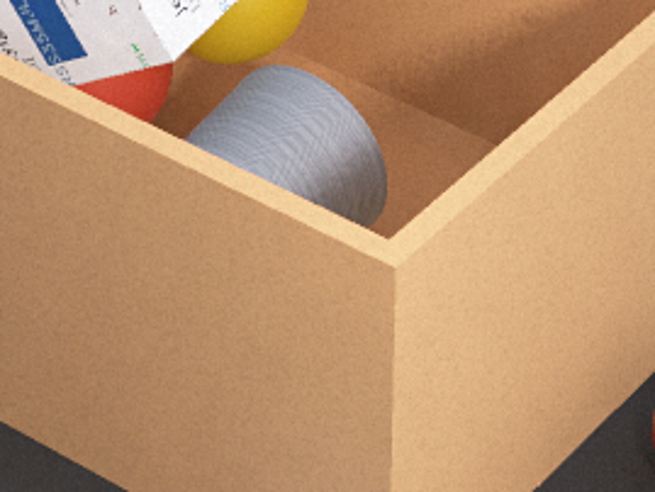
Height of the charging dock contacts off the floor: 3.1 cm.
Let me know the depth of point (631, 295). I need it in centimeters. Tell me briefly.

Its depth is about 125.7 cm.

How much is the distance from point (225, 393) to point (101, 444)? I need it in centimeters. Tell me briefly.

The distance is about 8.4 cm.

